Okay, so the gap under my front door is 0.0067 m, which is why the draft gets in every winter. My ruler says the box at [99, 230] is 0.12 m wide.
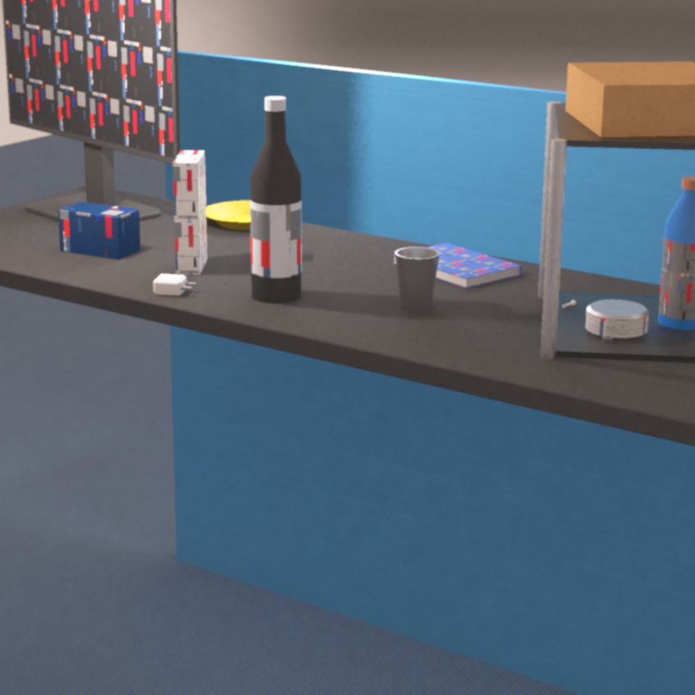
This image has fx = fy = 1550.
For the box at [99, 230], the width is 0.12 m.
